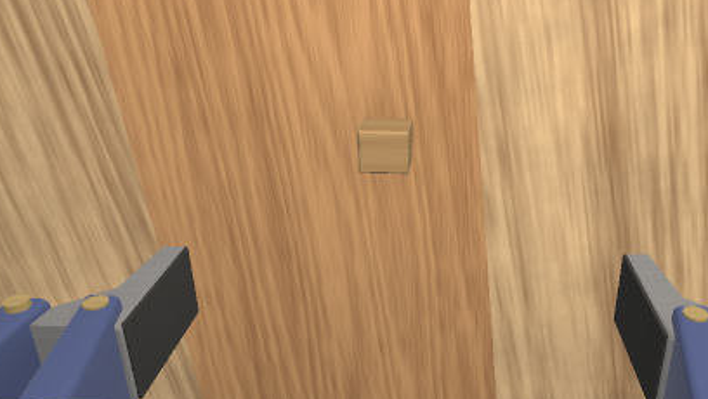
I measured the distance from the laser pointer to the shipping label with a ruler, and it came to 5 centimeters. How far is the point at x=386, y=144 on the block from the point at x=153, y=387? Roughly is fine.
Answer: 27 centimeters
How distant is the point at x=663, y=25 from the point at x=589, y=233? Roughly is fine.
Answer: 13 centimeters
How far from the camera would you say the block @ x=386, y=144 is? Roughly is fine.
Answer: 35 centimeters
